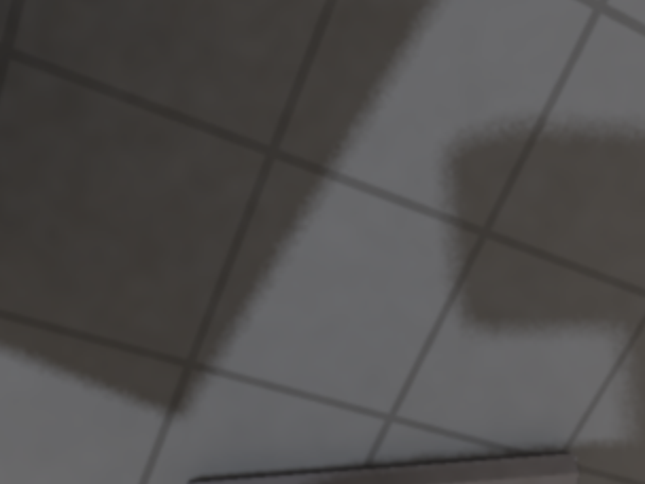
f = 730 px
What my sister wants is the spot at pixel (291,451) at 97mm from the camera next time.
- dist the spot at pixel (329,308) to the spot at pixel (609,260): 48mm.
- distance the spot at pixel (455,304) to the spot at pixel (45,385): 66mm.
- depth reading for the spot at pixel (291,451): 124mm.
